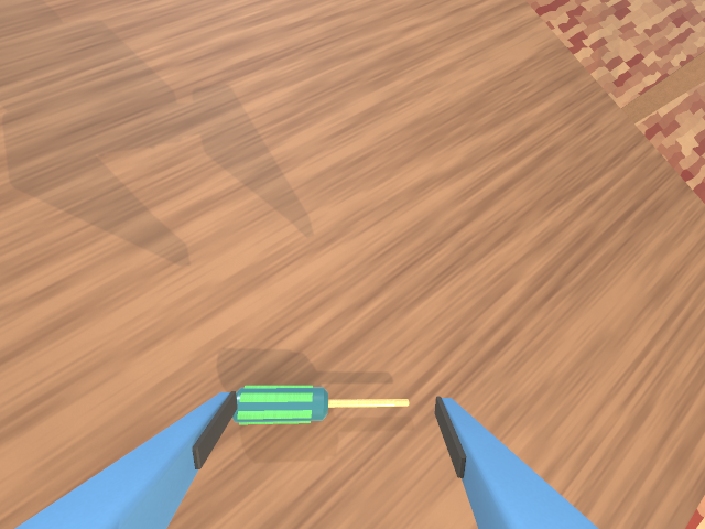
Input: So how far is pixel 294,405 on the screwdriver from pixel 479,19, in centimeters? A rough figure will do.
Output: Approx. 41 cm
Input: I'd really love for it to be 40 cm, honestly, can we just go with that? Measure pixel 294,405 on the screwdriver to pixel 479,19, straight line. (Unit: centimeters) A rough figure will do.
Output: Approx. 41 cm
